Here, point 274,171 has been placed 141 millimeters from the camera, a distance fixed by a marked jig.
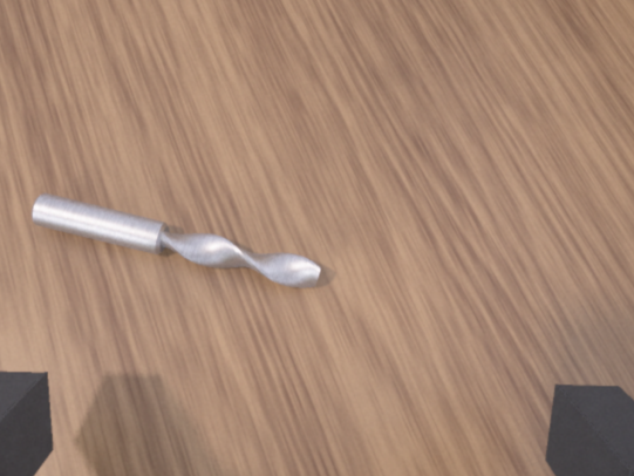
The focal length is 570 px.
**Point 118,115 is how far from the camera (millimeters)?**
142

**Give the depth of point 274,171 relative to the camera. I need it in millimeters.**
141

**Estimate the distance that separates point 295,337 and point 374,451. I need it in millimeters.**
29

